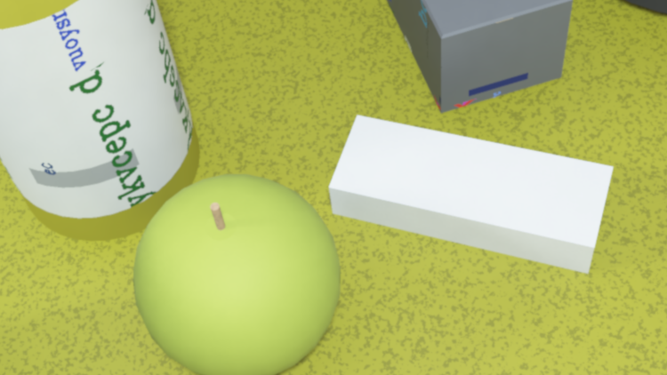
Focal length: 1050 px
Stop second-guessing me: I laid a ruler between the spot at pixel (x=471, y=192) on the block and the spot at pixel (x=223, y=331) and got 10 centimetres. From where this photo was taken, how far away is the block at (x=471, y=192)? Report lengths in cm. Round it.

~35 centimetres

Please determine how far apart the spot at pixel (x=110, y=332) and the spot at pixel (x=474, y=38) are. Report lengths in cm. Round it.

~16 centimetres

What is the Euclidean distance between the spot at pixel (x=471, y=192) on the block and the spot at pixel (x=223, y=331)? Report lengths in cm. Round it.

10 centimetres

